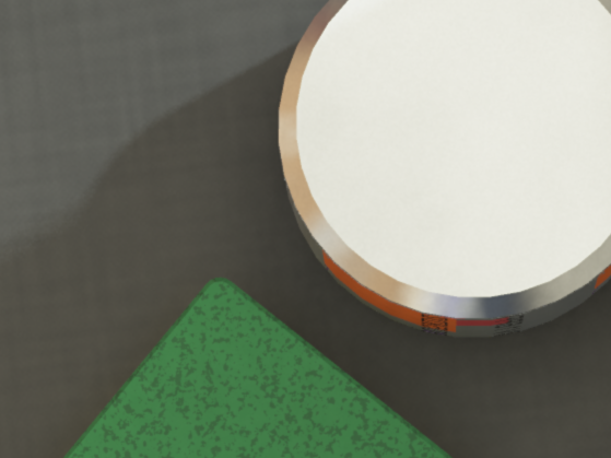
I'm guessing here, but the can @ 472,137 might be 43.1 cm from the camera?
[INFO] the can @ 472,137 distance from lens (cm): 73.5
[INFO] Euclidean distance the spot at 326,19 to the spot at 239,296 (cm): 6.4
